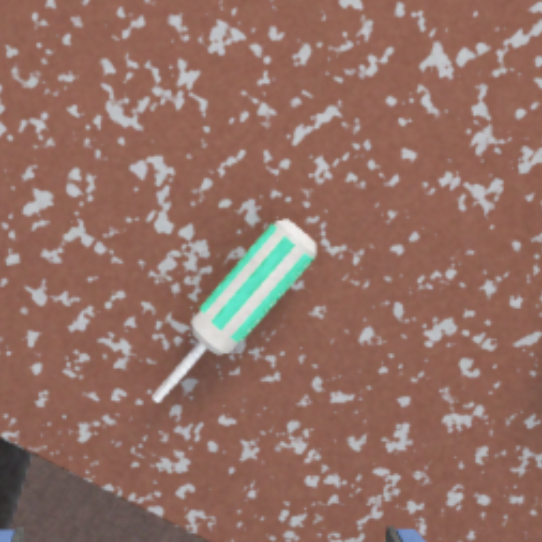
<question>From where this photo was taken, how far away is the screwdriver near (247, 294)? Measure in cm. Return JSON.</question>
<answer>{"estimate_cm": 31.2}</answer>
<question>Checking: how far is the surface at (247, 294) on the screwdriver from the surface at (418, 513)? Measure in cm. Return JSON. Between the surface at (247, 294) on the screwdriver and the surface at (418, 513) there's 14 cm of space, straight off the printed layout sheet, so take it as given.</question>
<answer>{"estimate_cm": 14}</answer>
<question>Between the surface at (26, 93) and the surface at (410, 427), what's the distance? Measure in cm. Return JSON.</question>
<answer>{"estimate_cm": 21}</answer>
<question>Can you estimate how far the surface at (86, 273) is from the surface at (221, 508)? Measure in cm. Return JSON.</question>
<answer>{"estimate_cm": 12.3}</answer>
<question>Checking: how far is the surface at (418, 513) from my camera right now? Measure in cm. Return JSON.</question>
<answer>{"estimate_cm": 36}</answer>
